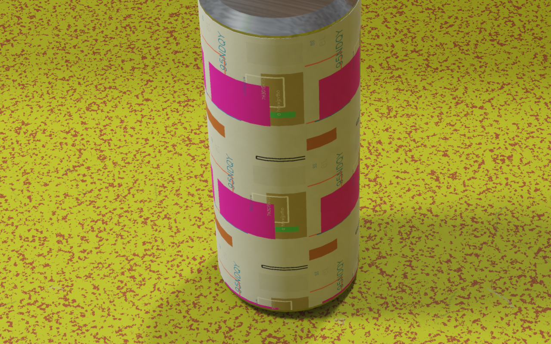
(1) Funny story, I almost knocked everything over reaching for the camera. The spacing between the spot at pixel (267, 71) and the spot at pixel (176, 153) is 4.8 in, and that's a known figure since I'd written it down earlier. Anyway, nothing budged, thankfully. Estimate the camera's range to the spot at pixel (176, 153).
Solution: Roughly 20 in.
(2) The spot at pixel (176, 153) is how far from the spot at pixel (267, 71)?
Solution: 4.8 in.
